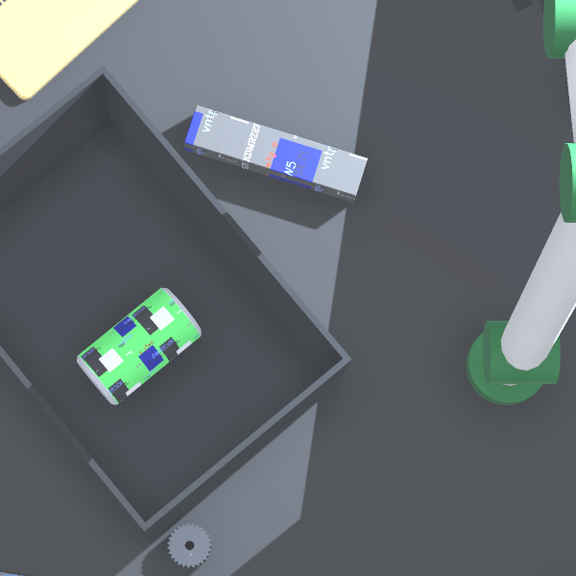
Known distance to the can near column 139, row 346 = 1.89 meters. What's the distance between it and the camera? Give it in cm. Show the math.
Distance ~ 189.0 cm (given)
So the depth is 189.0 cm.
